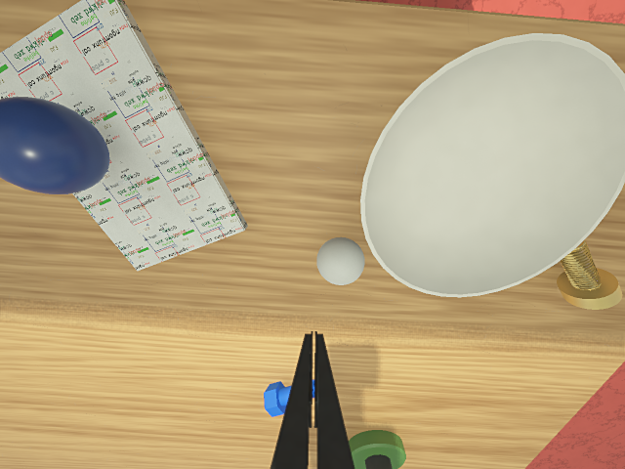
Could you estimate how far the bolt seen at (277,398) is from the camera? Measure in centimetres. 29 centimeters
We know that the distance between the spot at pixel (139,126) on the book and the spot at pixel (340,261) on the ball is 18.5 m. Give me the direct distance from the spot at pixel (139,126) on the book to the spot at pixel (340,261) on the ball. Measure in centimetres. It looks closer to 18.5 centimeters, so I'd double-check that 18.5 m.
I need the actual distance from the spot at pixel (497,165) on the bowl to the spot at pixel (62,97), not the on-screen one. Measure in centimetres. 33.5 centimeters
